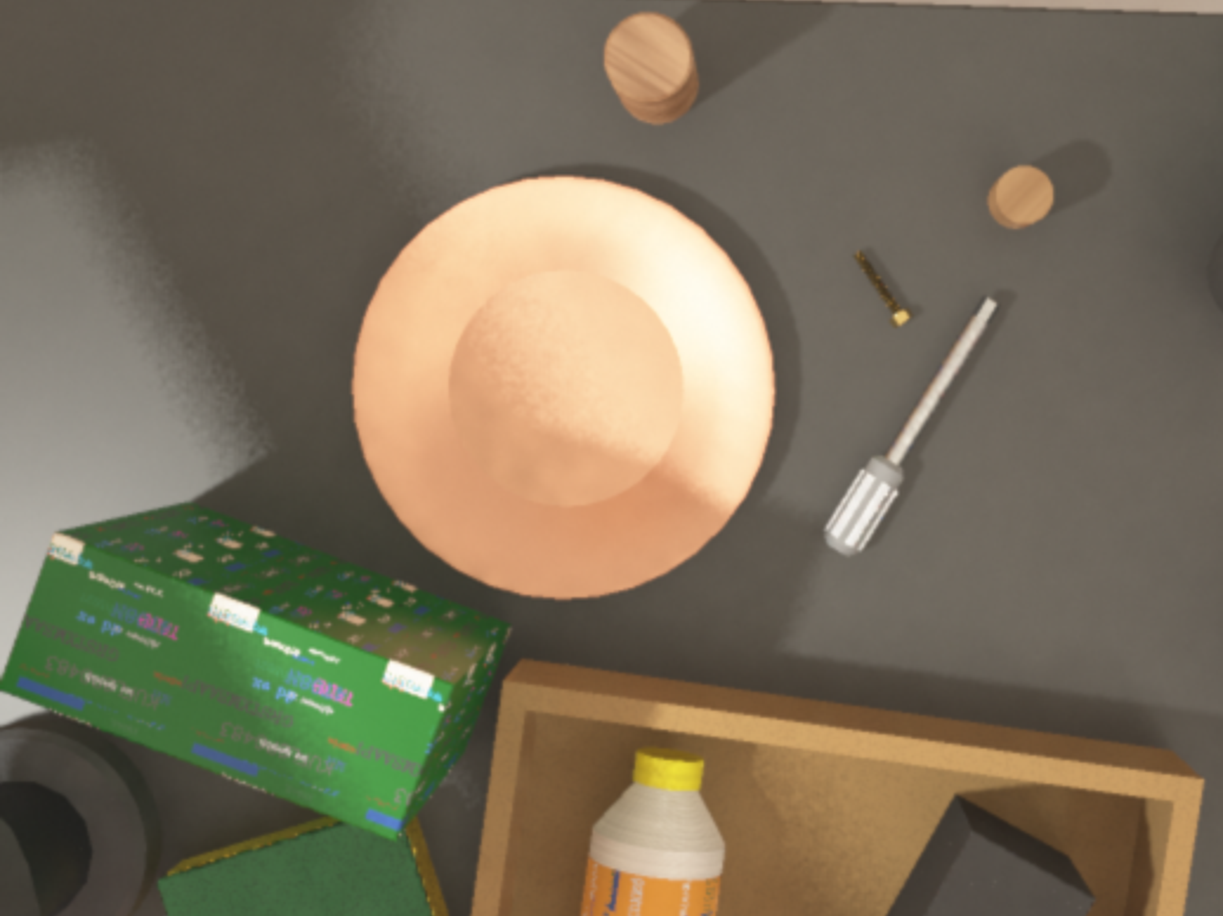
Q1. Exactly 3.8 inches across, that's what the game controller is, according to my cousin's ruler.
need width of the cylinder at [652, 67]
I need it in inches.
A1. 1.4

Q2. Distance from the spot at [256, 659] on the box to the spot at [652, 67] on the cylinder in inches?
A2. 11.6

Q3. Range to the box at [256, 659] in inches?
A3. 33.4

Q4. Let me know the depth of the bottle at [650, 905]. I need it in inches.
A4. 39.2

